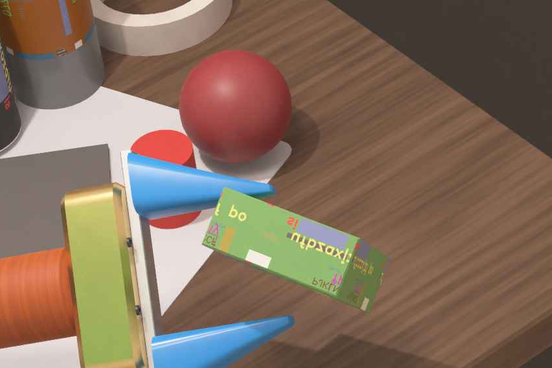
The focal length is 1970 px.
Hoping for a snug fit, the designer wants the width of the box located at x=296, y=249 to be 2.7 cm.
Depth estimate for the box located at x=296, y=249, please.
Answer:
92.5 cm
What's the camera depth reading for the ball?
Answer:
113.2 cm
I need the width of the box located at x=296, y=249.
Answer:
3.1 cm
